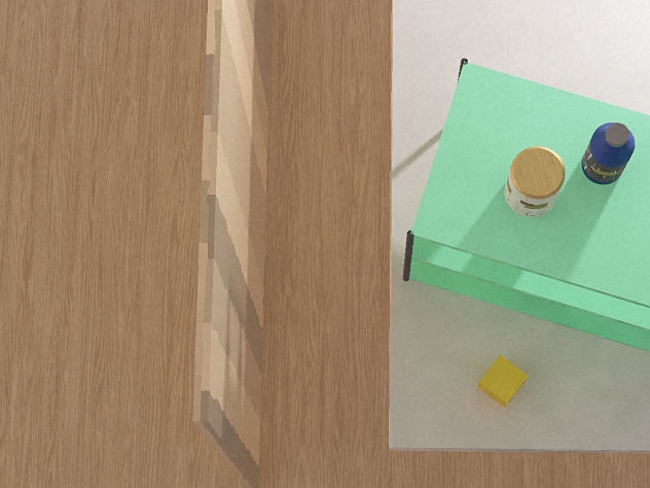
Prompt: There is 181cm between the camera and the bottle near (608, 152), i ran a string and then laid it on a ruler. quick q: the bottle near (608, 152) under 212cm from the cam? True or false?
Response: true

